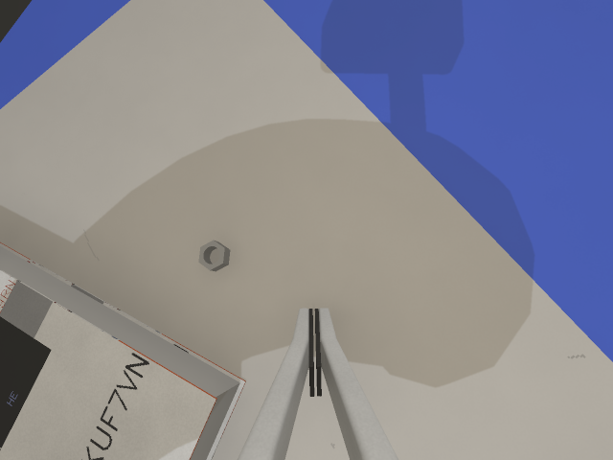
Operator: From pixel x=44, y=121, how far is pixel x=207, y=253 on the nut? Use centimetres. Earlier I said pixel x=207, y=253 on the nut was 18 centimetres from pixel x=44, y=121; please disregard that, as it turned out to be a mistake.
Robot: 14.5 centimetres
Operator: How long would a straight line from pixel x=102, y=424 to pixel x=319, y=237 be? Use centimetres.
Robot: 11.7 centimetres
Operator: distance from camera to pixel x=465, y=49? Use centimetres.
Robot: 17 centimetres
